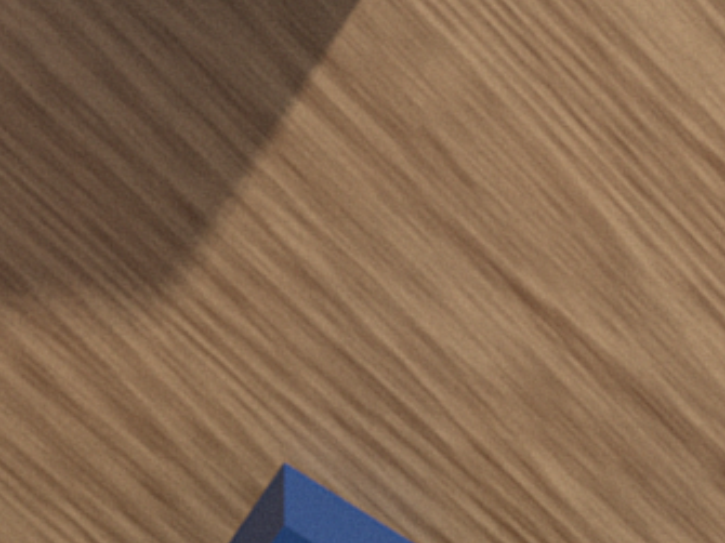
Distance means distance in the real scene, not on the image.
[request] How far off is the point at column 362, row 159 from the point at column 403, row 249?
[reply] roughly 0.5 inches
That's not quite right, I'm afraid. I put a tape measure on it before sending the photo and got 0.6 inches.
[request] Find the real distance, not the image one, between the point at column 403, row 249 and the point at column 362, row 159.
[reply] 0.6 inches
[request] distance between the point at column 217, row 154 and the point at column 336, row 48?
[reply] roughly 0.9 inches
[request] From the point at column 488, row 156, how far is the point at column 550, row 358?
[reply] roughly 1.3 inches
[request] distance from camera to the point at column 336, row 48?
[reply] roughly 7 inches
